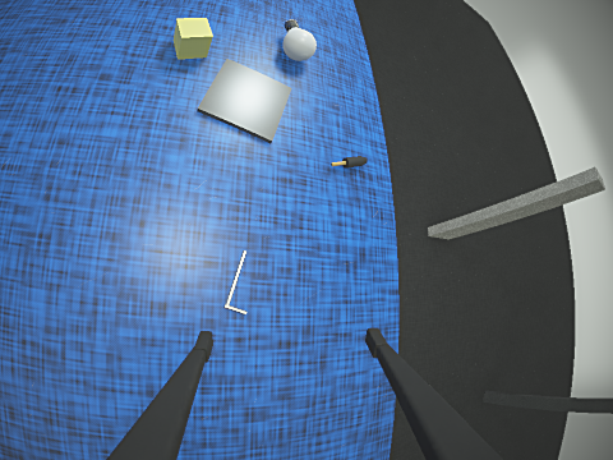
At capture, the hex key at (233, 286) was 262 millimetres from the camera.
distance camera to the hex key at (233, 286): 262 millimetres
